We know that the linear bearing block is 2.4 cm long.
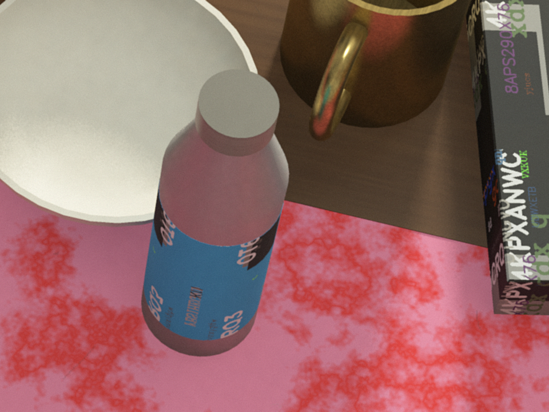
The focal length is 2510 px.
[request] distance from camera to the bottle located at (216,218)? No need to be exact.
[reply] 95 cm
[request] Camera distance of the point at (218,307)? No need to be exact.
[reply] 101 cm
